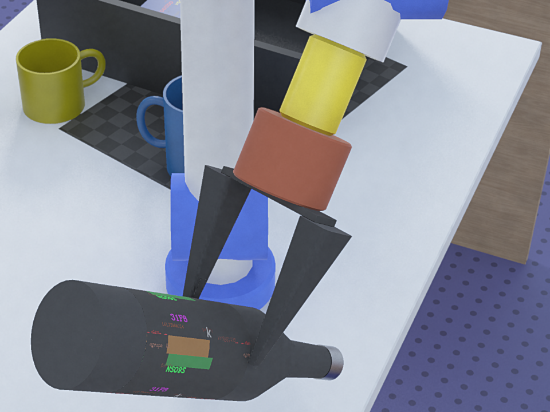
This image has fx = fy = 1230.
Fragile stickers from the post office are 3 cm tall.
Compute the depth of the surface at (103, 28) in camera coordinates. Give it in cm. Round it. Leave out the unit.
162
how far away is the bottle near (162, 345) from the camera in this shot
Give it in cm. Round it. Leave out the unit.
87
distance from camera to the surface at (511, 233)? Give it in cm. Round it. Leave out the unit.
235
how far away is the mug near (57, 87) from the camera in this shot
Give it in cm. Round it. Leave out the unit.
155
